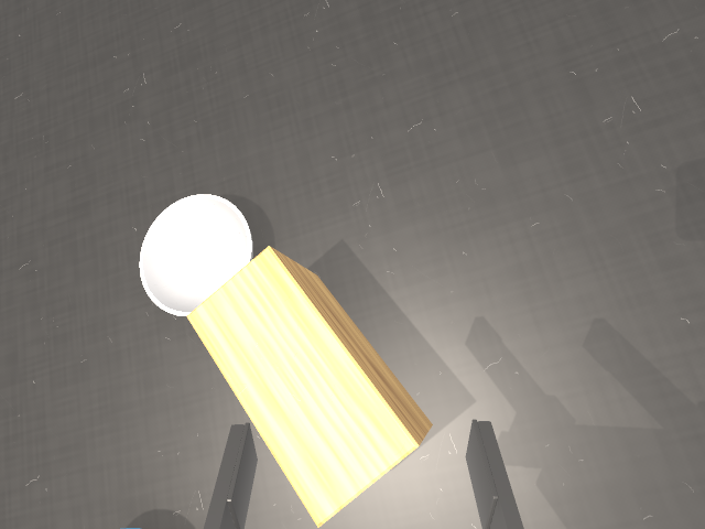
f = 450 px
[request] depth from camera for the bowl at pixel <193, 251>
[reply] Approximately 352 mm.
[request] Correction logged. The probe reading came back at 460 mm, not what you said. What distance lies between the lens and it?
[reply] It's 460 mm, as stated.
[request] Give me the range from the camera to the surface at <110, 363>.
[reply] 461 mm from the camera.
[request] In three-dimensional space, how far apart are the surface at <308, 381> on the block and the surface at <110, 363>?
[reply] I get 278 mm.
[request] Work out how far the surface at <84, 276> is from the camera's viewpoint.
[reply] It's 493 mm away.
